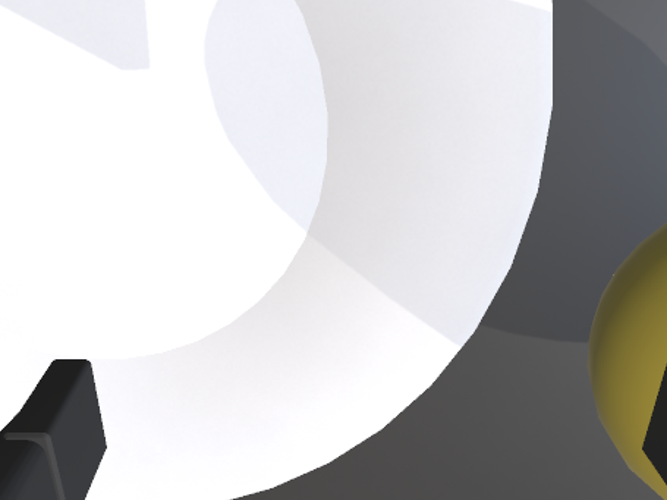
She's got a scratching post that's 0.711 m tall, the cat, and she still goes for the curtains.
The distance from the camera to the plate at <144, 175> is 0.149 m.
